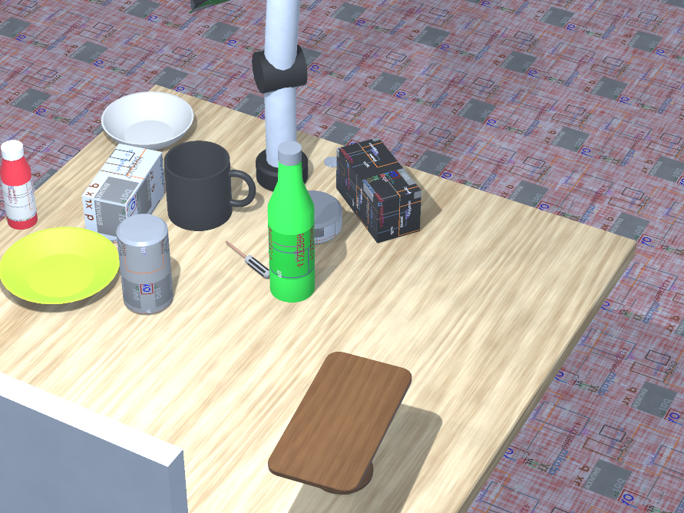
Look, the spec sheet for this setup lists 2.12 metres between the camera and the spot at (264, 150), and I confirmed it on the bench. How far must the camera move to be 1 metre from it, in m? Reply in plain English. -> That comes to 1.12 metres.
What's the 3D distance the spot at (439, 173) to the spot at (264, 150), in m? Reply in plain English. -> Straight line: 0.99 metres.
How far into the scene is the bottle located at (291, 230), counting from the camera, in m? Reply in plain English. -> The depth is 1.88 metres.
